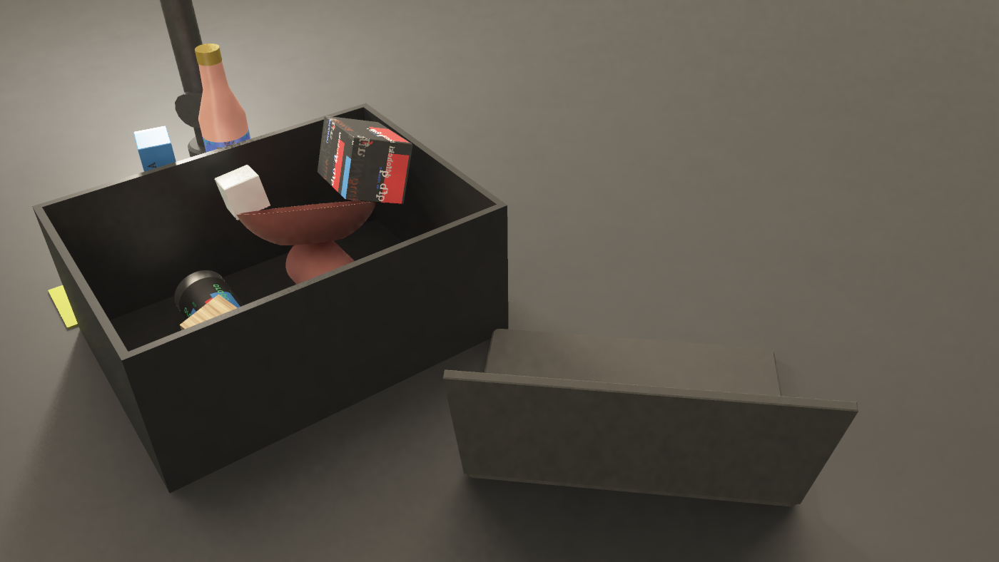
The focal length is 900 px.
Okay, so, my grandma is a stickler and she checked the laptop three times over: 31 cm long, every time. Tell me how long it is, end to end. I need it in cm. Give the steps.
Physical size: about 31.0 cm (given)
Answer: 31.0 cm
